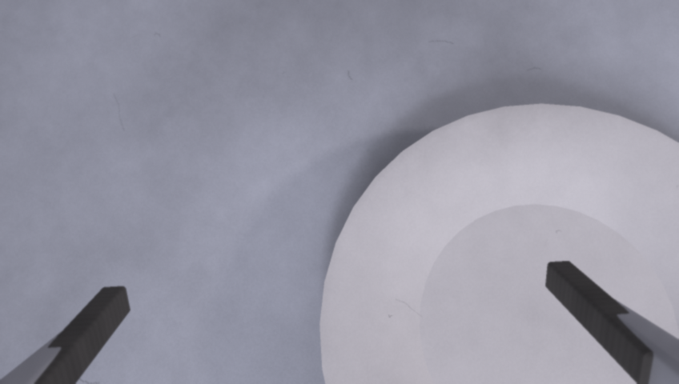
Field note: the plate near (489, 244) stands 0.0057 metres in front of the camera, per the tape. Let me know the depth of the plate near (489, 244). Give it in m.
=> 0.0057 metres can't be right. It looks like about 0.187 metres.
